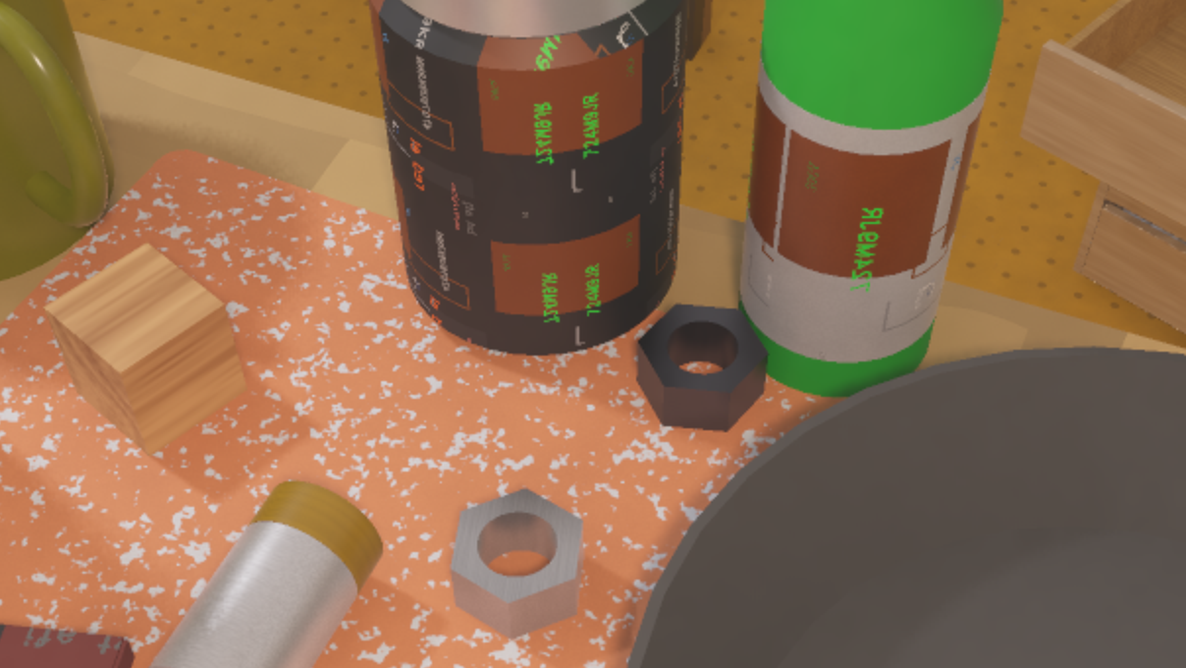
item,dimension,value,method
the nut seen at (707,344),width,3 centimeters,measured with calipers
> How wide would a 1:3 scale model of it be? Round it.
It works out to 1 centimeter.
